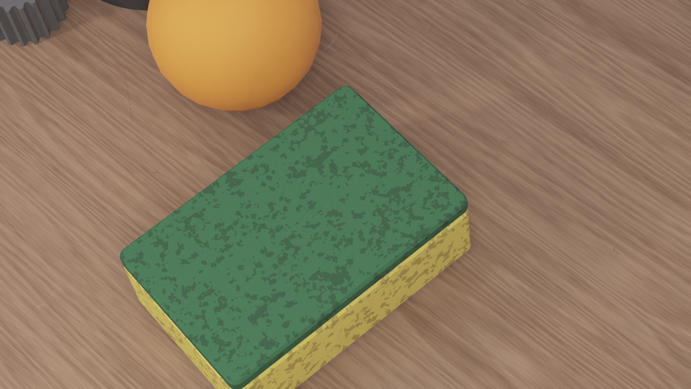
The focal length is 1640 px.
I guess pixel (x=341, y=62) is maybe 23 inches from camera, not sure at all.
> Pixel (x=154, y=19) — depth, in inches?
24.1 inches
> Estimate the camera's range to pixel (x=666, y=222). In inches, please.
23.7 inches
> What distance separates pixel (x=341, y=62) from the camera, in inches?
25.7 inches
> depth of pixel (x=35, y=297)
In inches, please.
24.1 inches
